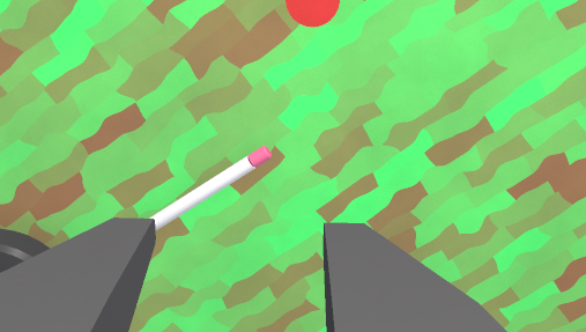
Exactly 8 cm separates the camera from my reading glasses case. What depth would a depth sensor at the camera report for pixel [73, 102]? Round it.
Roughly 41 cm
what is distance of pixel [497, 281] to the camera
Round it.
Roughly 45 cm
